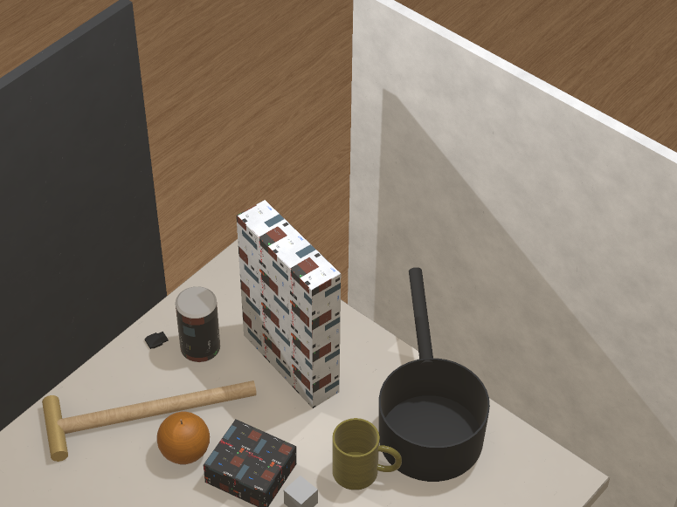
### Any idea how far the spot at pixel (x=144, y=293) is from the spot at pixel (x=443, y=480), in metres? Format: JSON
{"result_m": 0.89}

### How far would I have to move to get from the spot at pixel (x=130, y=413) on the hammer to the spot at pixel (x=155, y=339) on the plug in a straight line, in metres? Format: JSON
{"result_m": 0.16}

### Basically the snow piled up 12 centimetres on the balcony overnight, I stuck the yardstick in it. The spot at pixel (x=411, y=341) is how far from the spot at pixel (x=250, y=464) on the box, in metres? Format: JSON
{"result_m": 0.87}

